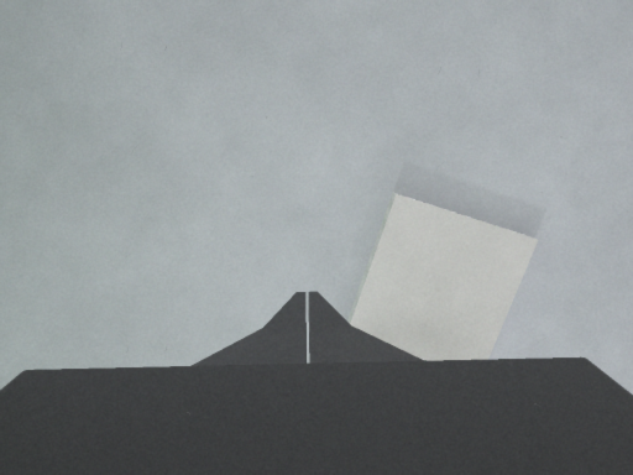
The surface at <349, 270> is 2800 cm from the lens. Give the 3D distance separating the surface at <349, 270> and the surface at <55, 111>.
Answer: about 17.3 cm
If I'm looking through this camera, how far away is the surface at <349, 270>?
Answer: 2800 cm can't be right. It looks like about 27 cm.
